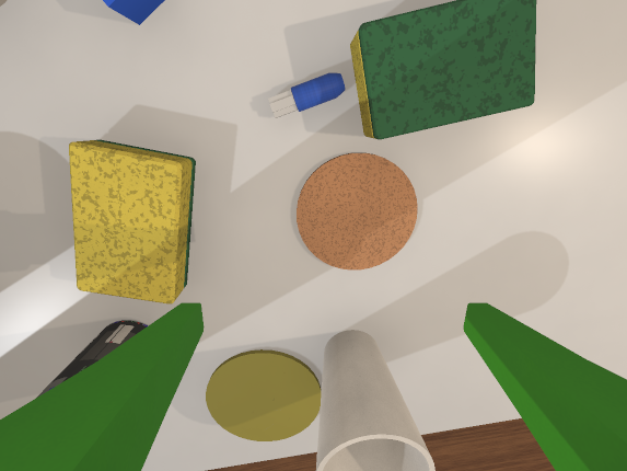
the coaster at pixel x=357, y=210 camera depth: 21.5 centimeters.
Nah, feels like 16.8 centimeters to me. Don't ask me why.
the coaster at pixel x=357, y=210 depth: 21.5 centimeters.
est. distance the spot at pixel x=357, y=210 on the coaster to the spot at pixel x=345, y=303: 7.8 centimeters.
